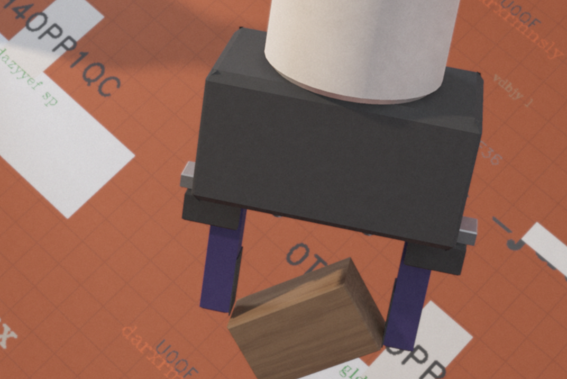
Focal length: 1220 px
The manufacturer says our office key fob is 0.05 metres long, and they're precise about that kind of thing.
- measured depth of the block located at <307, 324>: 0.48 metres.
